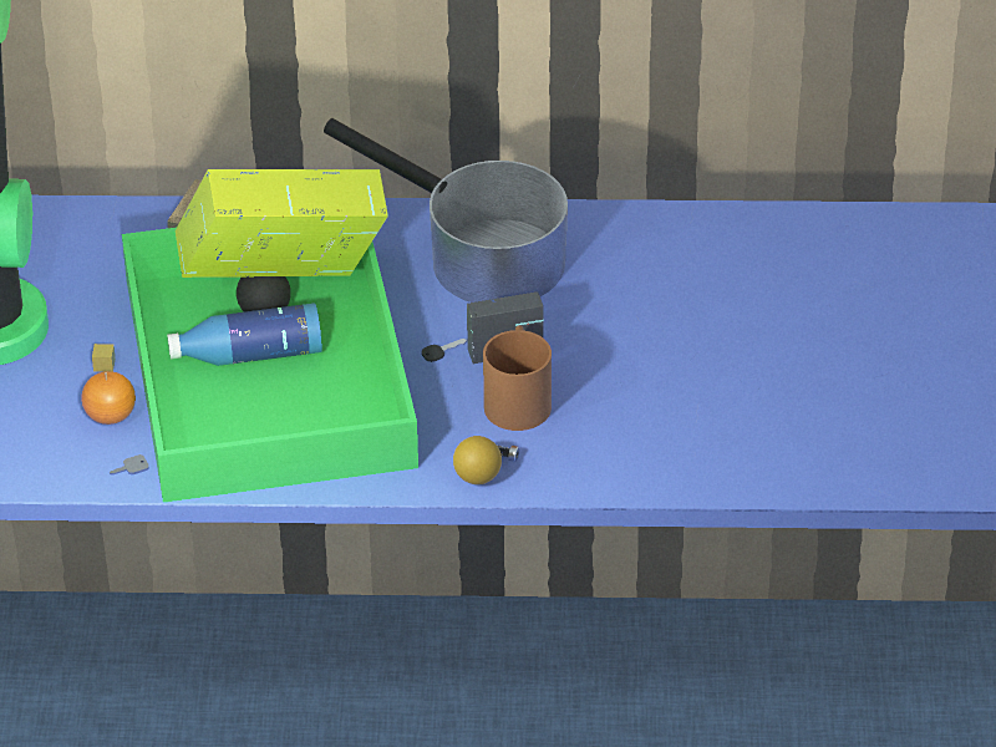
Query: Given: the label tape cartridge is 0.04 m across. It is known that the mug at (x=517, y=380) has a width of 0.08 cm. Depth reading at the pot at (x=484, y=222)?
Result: ~4.45 m
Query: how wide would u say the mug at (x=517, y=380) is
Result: Roughly 0.08 m. The 0.08 cm figure must have the wrong number or unit.
